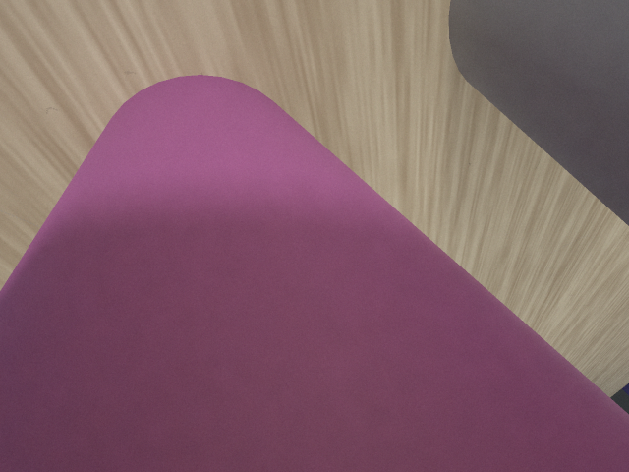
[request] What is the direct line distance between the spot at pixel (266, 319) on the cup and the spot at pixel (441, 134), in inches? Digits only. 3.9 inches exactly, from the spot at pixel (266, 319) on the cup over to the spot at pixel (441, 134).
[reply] 3.9
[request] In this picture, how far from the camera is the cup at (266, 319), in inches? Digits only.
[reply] 0.7
